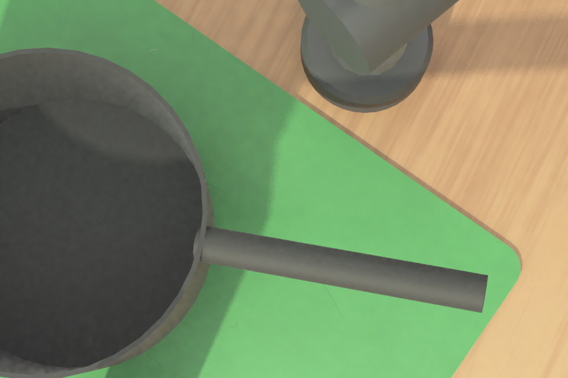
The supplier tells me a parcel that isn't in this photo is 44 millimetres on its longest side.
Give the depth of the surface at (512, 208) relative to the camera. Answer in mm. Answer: 782 millimetres
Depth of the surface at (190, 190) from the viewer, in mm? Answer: 778 millimetres
